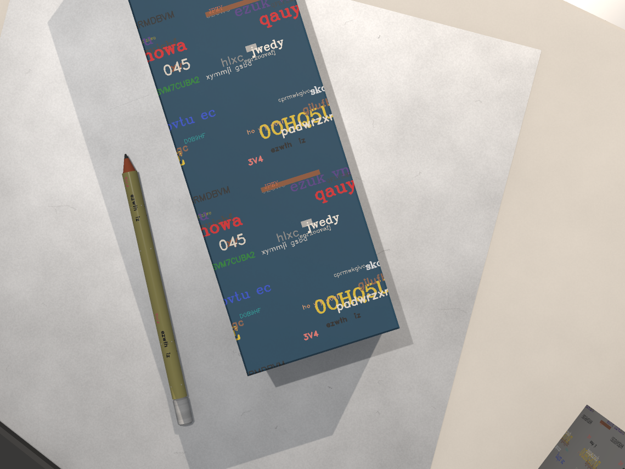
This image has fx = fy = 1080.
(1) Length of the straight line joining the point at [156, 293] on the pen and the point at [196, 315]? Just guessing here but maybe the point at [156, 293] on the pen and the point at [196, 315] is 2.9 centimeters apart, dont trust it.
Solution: 2.3 centimeters
